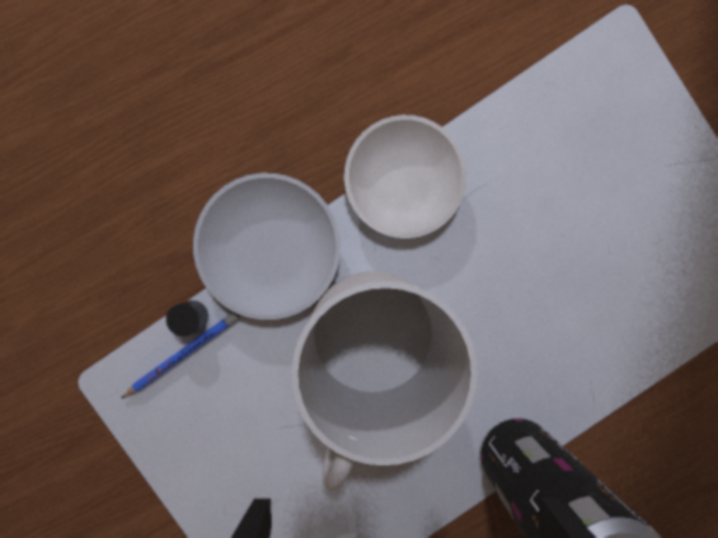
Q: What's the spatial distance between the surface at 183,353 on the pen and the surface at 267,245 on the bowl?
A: 9.5 cm
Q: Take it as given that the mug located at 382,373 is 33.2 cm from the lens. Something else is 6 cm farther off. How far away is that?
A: 39.2 cm
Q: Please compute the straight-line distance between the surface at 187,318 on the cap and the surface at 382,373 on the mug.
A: 13.8 cm
